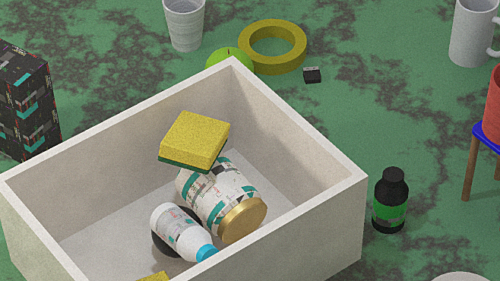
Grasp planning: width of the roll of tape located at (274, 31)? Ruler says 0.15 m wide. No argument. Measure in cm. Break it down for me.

True size ≈ 15.0 cm, as given
No estimate is needed, so the answer is 15.0 cm.
